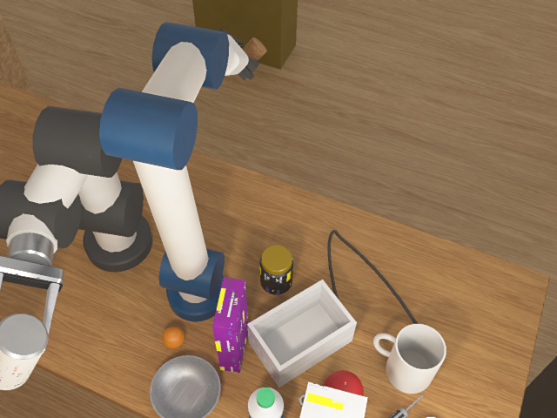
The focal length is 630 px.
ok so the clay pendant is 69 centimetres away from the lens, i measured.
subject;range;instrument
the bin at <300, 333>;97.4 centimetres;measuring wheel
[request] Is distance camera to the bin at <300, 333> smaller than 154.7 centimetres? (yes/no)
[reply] Yes.
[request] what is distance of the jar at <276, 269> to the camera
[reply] It's 95.2 centimetres away.
